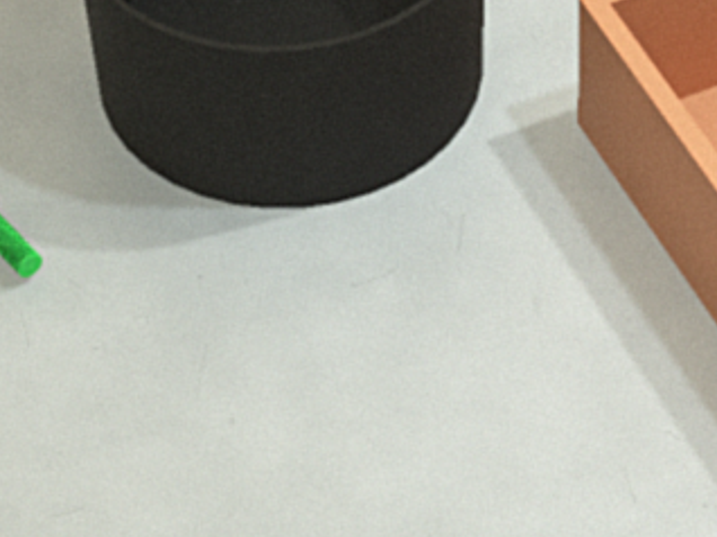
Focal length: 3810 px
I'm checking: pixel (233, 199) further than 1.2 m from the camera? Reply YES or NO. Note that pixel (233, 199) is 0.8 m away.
NO
